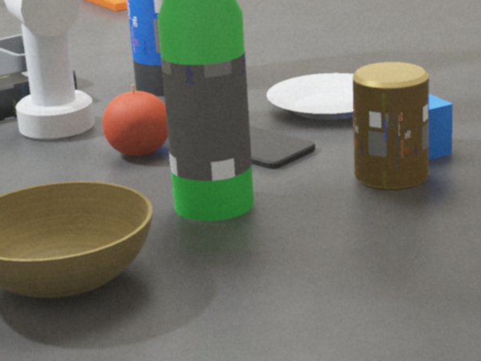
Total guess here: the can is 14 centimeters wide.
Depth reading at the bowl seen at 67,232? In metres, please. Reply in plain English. The depth of the bowl seen at 67,232 is 0.993 m.
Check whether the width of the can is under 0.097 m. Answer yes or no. Yes
